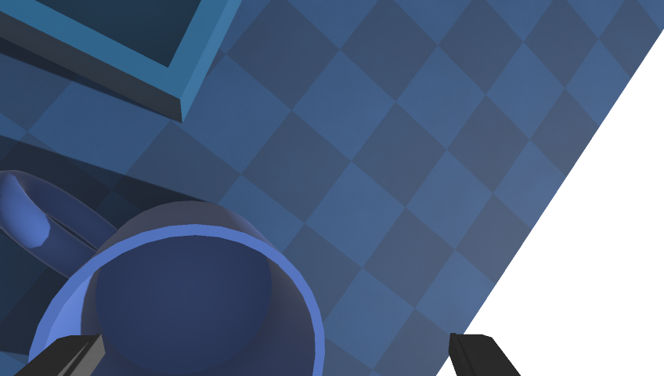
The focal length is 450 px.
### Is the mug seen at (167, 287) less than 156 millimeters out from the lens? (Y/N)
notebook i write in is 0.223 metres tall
N

